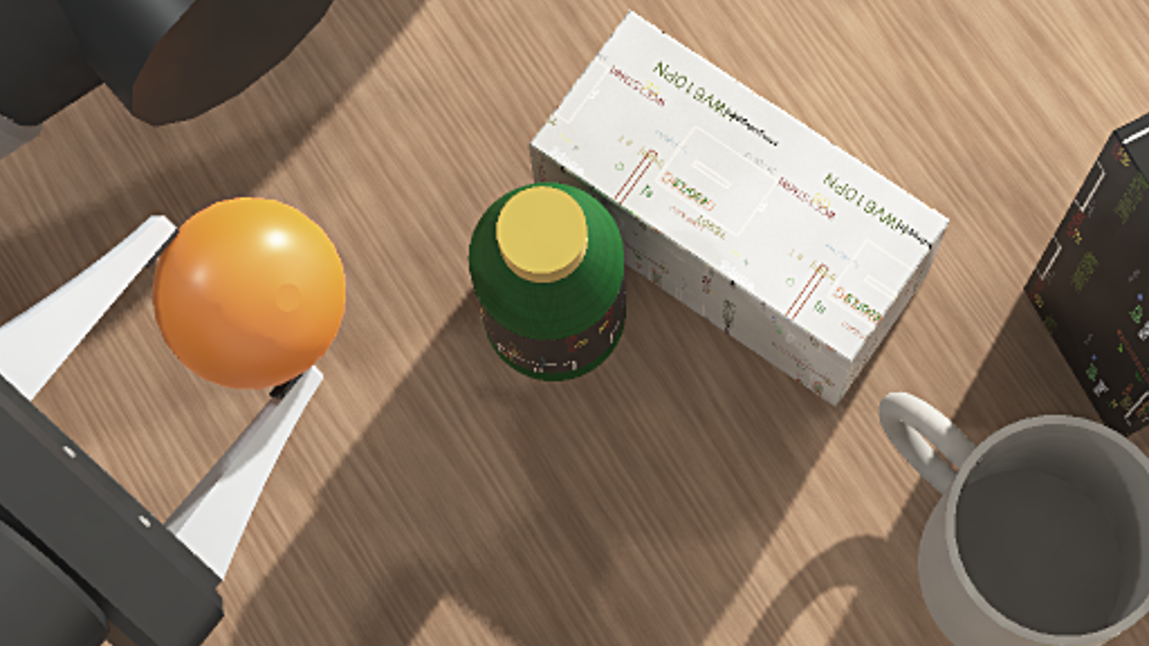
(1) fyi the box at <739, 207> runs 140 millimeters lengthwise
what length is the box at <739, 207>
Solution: 140 millimeters
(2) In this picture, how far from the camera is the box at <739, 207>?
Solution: 869 millimeters
